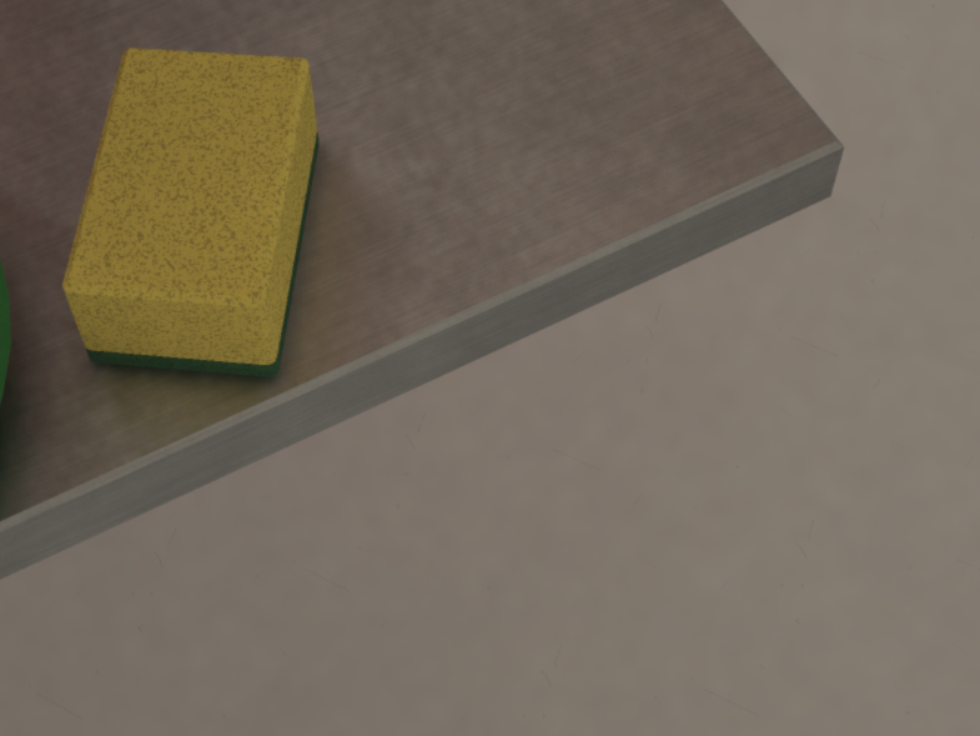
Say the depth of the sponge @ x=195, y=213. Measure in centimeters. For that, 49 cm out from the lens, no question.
49
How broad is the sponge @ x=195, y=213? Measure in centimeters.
6.4
